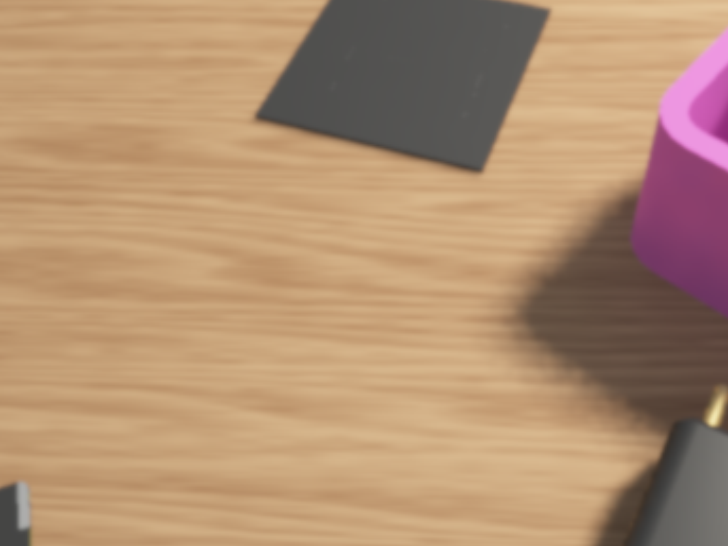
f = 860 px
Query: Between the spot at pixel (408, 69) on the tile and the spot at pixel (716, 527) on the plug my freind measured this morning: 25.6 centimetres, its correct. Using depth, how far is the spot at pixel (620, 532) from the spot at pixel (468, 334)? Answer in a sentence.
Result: It comes to 9.3 centimetres.
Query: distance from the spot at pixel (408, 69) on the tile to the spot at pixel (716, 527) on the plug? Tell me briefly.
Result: 25.6 centimetres
